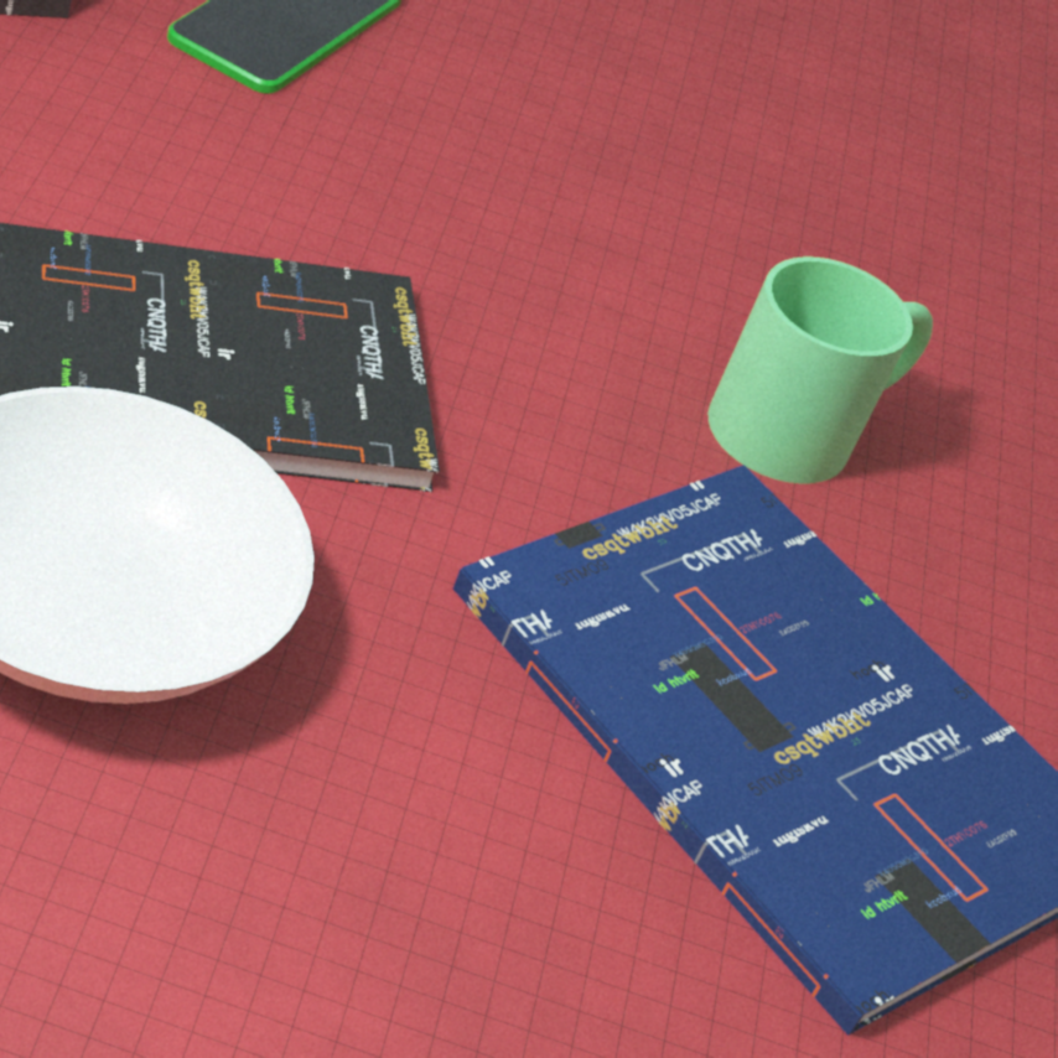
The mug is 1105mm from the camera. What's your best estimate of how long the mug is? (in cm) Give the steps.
Depth: about 110.5 cm (from the question)
Edge pixels: (765, 475), (866, 272)
Size in pixels = sqrt((866 - 765)^2 + (475 - 272)^2) = 227 px
Focal length: about 2360 px
Physical size = depth * size in pixels / focal length = 110.5 * 227 / 2360 = 10.6 cm
